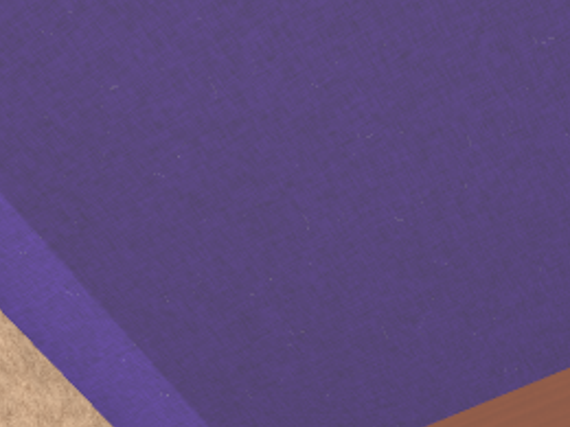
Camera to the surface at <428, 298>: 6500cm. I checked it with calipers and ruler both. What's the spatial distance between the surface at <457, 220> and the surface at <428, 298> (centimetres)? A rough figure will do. ~11cm
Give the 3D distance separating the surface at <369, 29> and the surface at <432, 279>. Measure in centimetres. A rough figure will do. ~32cm
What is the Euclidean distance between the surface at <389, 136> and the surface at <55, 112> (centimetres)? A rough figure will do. ~36cm
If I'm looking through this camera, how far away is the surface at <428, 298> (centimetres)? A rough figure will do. That 6500cm doesn't fit this picture. I'd estimate 117cm.
